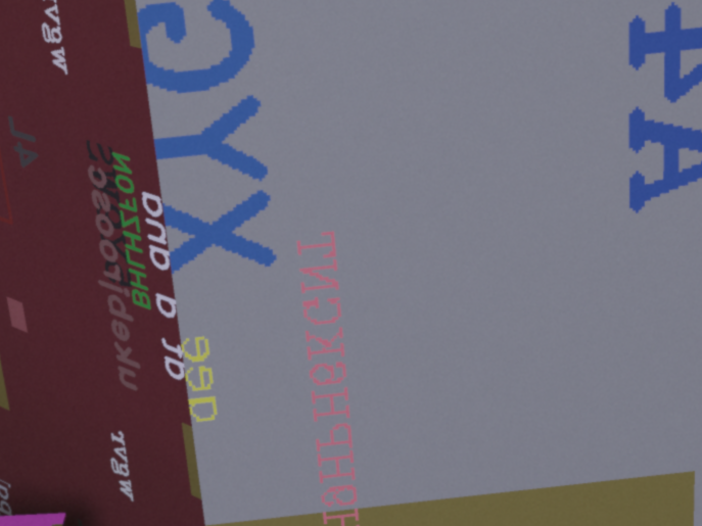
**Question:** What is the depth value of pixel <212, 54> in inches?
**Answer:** 7.4 in

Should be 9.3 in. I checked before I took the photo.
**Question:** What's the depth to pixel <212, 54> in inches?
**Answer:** 9.3 in

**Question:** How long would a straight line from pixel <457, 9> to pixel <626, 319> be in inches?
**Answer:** 2.1 in

